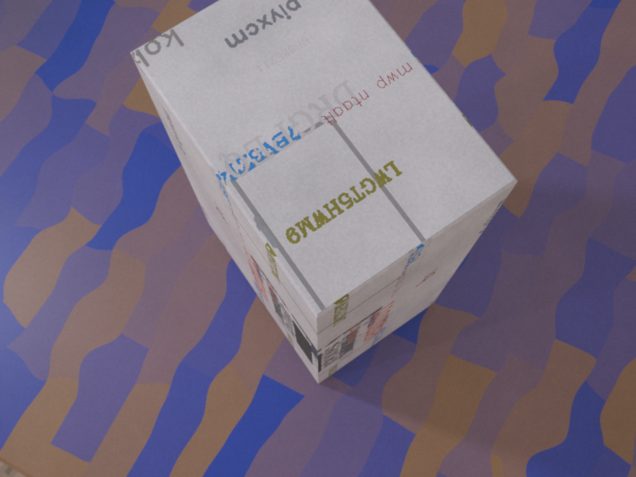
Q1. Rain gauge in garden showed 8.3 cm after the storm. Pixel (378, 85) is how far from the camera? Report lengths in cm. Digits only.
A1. 20.5

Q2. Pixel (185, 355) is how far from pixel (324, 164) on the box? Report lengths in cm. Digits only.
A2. 17.1

